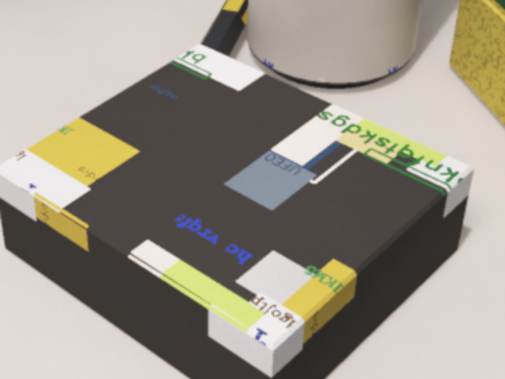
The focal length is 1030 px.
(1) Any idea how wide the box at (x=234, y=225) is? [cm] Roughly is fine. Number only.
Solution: 9
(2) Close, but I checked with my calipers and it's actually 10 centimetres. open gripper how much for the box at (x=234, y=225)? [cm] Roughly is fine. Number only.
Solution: 10
